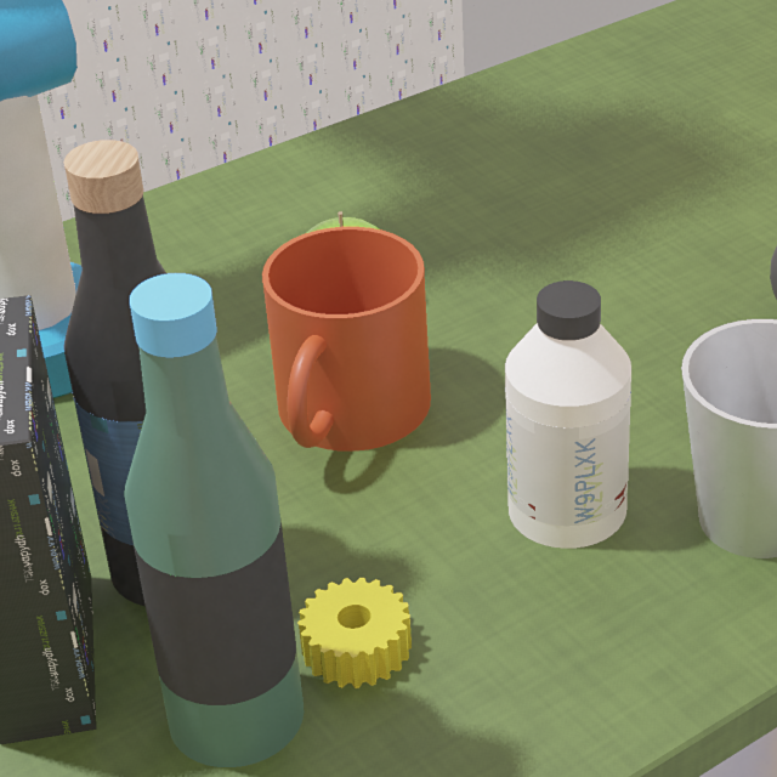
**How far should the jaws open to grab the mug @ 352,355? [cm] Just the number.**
8

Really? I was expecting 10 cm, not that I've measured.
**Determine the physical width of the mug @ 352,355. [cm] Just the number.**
8

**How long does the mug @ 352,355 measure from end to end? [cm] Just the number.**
11.9

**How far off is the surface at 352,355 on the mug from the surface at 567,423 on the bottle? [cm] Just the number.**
13.3

